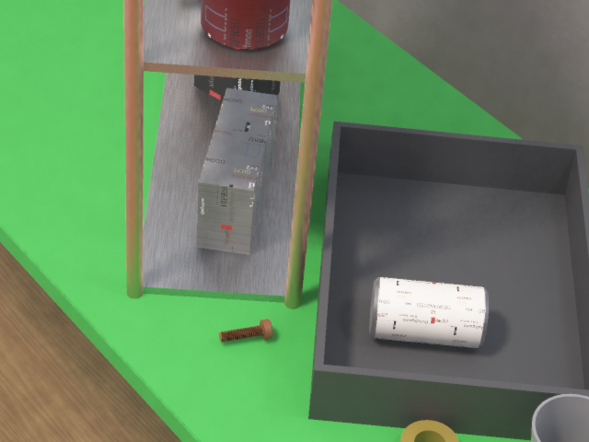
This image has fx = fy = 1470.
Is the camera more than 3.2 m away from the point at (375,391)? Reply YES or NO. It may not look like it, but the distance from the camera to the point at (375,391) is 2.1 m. NO
